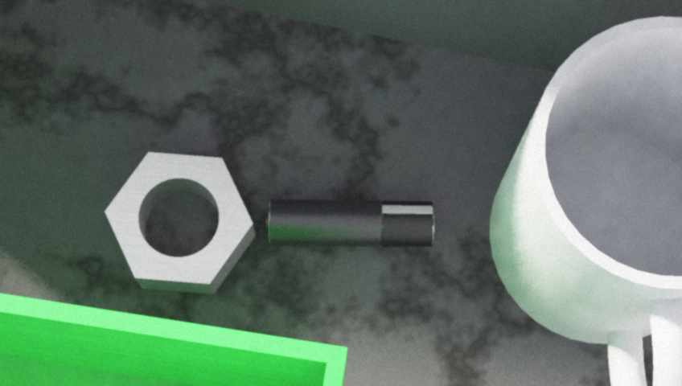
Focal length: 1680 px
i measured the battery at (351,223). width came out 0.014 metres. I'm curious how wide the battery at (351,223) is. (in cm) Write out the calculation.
Real span ~ 1.4 cm (given)
So the width is 1.4 cm.
